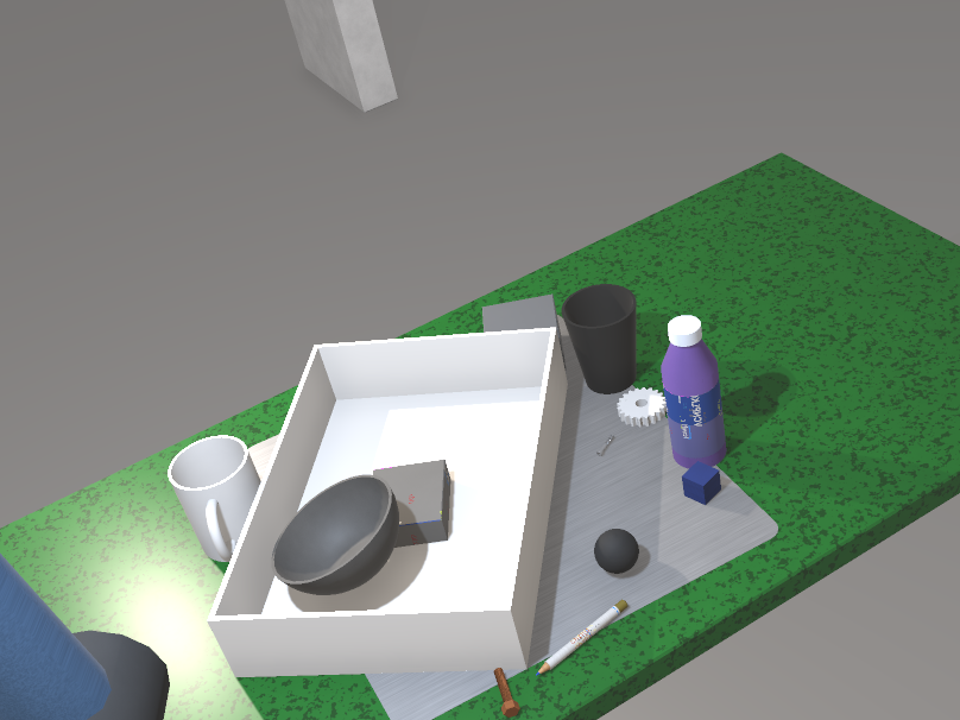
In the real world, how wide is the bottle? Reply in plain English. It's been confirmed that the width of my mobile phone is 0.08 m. Roughly 0.051 m.
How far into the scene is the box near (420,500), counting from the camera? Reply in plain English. Close to 1.225 m.
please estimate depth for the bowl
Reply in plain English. 1.208 m or so.
